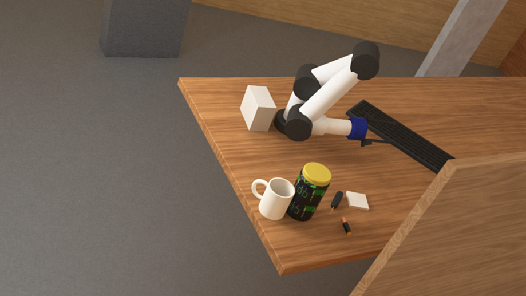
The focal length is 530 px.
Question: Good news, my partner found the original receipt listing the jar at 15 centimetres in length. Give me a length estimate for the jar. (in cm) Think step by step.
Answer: True size ≈ 15.0 cm, as given
No estimate is needed, so the answer is 15.0 cm.
